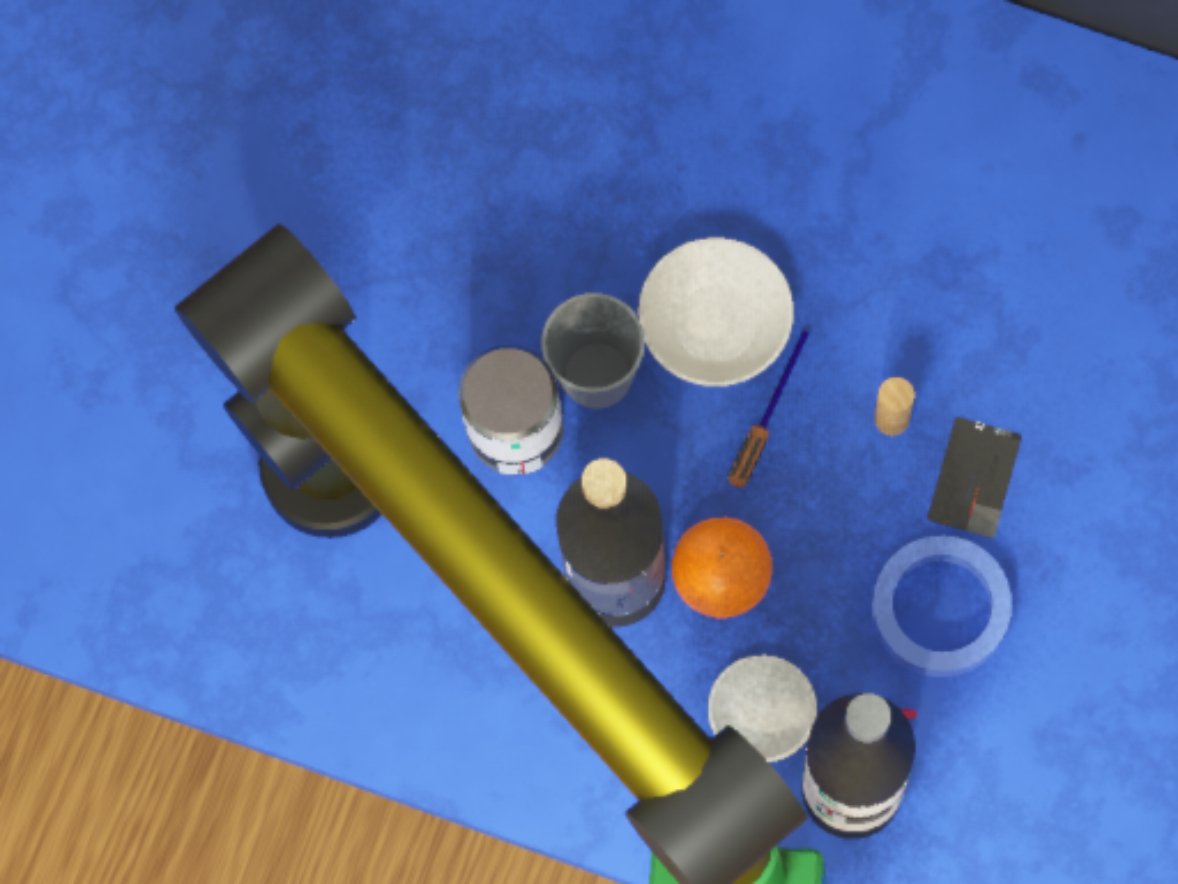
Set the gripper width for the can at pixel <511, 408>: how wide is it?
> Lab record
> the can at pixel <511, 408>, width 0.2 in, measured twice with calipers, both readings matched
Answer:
That 0.2 in doesn't fit this picture. I'd estimate 0.2 ft.
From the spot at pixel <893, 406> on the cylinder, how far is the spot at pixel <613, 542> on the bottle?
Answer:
I get 1 ft.
